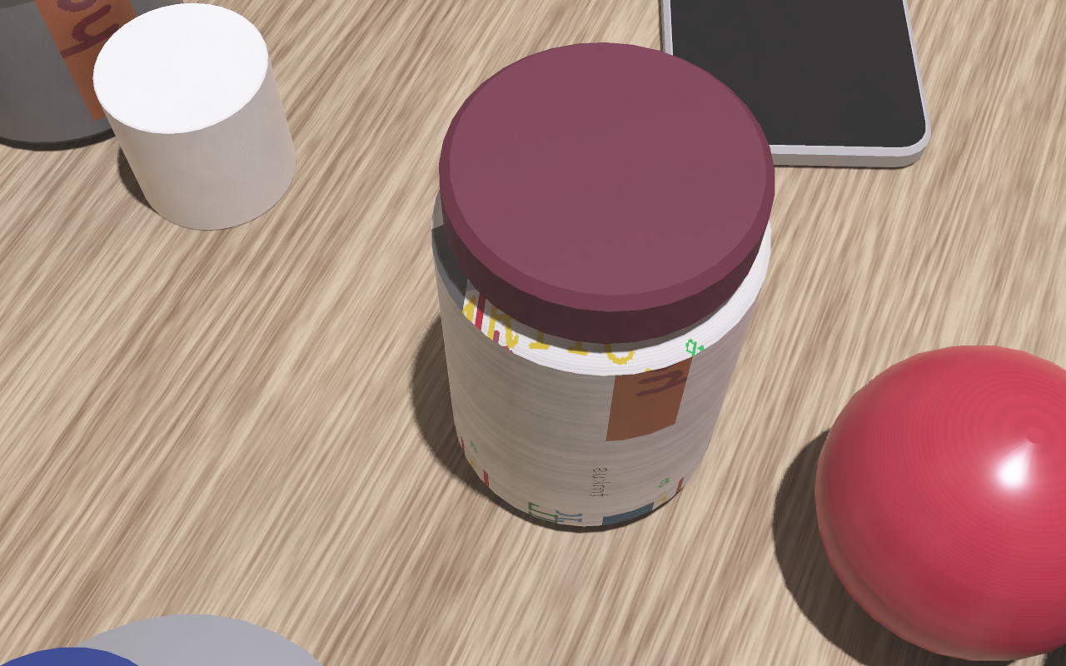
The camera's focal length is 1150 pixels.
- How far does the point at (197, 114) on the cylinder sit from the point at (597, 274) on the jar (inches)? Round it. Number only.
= 6
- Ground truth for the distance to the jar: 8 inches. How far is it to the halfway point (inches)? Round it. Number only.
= 4
